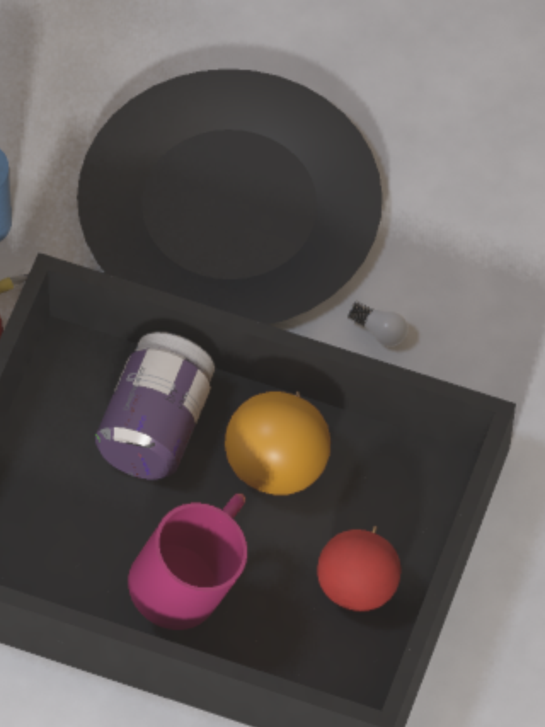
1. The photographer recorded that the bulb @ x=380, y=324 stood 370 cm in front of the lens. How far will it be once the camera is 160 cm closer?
210 cm
